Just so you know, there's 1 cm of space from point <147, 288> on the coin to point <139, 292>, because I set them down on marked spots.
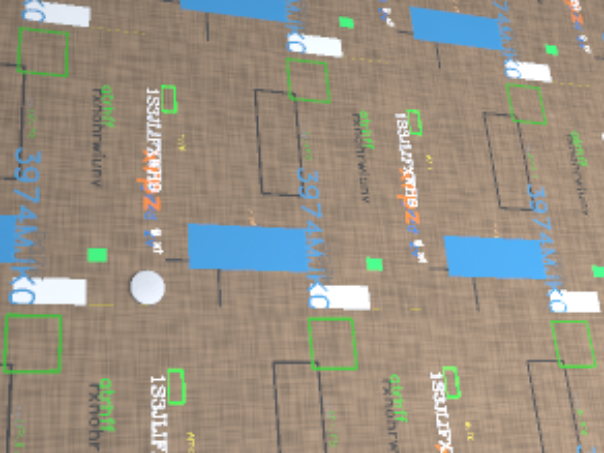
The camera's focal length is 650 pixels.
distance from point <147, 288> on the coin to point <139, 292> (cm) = 1
